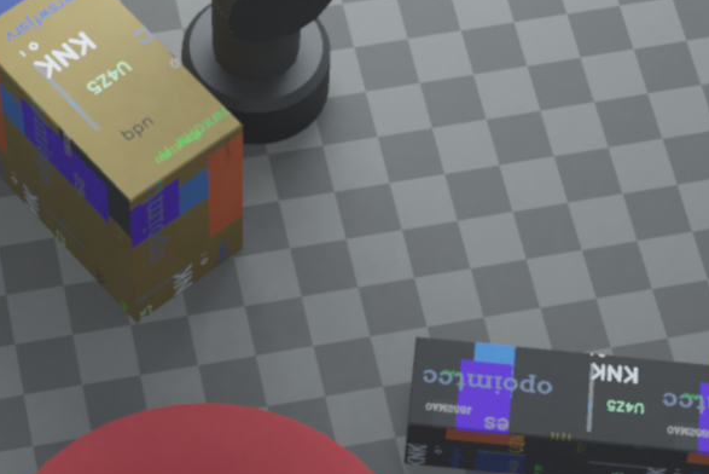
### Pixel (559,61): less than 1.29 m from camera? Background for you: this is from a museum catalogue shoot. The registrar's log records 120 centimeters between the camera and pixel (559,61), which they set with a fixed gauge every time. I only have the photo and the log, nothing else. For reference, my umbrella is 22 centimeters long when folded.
Yes.

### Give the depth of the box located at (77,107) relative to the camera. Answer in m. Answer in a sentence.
In camera coordinates, the box located at (77,107) has a depth of 1.08 m.

